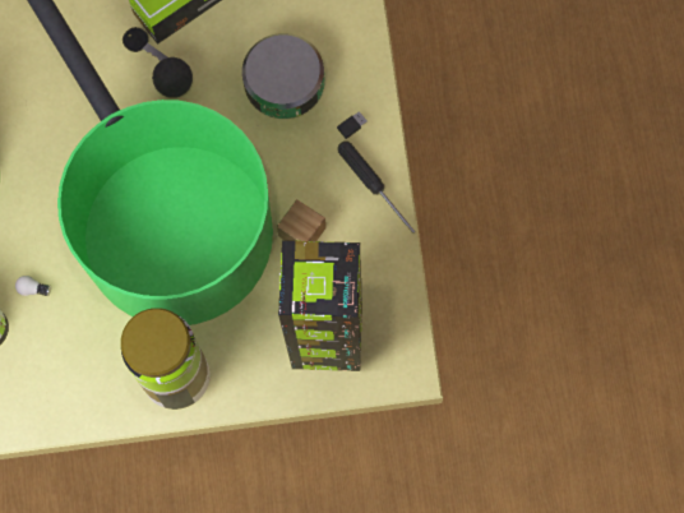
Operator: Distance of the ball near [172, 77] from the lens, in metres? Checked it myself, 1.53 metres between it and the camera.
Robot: 1.53 metres
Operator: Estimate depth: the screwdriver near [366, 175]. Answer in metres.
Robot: about 1.52 metres
